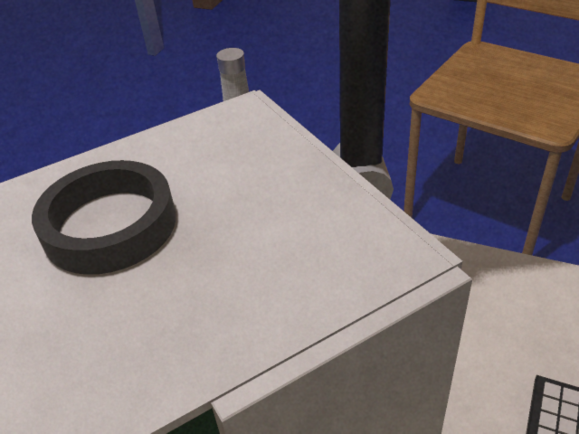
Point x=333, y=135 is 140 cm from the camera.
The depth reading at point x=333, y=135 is 140 cm.
